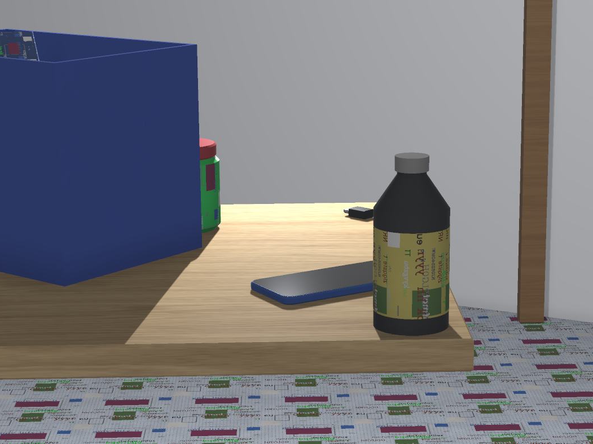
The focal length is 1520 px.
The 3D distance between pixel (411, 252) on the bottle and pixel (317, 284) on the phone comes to 0.18m.
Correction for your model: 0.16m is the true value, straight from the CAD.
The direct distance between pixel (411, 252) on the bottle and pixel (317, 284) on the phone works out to 0.16m.
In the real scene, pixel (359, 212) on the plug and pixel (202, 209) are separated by 0.17m, point to point.
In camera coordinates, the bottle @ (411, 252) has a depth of 1.17m.
